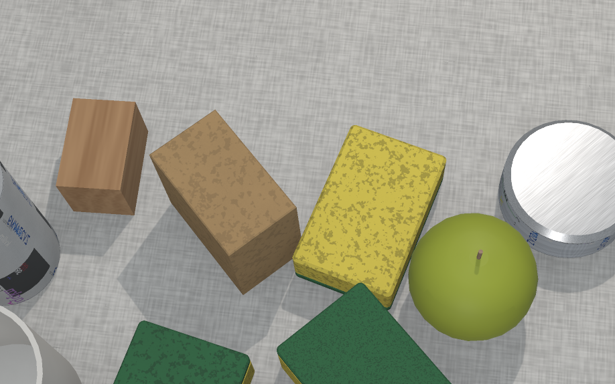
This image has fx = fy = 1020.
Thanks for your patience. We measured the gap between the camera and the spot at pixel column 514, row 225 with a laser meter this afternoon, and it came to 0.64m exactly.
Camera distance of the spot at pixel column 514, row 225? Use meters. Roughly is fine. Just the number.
0.64
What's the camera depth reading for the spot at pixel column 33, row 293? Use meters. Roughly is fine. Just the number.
0.64
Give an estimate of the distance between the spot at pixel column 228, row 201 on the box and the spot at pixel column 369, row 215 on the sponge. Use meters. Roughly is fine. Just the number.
0.09
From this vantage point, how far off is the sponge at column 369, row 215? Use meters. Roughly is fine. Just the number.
0.63
